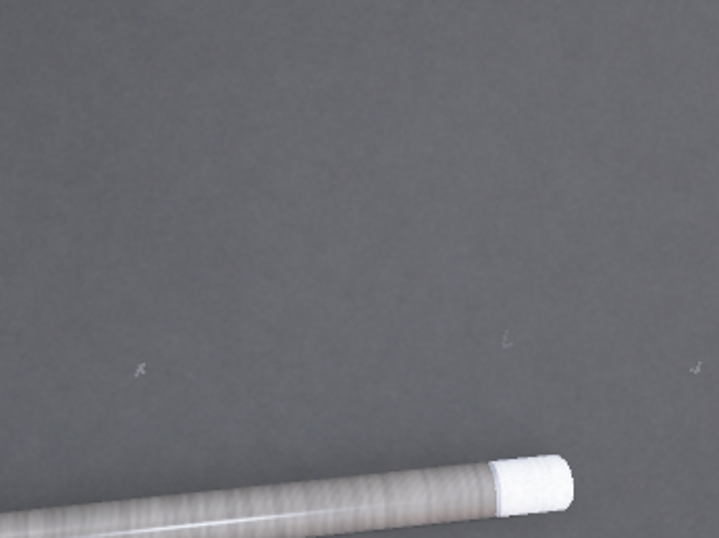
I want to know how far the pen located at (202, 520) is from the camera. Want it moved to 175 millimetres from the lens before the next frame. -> about 193 millimetres
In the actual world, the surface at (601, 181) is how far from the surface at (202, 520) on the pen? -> about 98 millimetres
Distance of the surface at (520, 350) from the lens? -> about 211 millimetres
